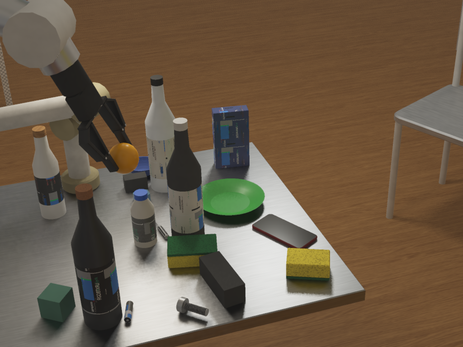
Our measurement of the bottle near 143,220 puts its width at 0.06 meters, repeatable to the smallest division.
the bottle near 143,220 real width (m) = 0.06
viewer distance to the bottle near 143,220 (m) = 1.83
